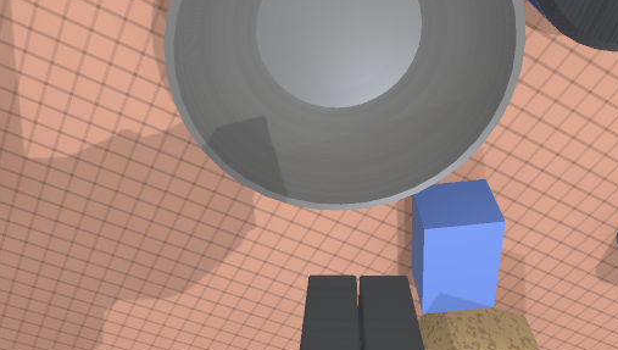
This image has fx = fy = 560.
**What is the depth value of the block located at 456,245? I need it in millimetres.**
About 243 millimetres

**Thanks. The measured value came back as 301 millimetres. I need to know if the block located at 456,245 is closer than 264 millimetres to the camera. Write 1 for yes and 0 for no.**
0

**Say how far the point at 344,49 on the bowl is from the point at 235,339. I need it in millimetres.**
About 231 millimetres

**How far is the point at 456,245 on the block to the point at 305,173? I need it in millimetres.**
About 93 millimetres

